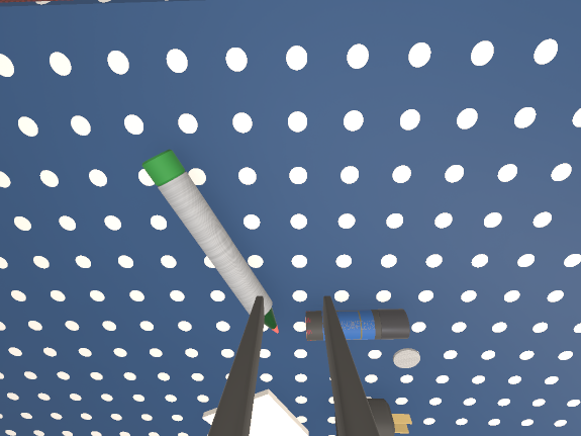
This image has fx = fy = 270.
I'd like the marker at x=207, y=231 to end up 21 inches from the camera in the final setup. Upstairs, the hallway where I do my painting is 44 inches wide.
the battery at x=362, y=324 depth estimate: 6.7 inches
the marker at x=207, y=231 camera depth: 5.7 inches
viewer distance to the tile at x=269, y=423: 9.4 inches
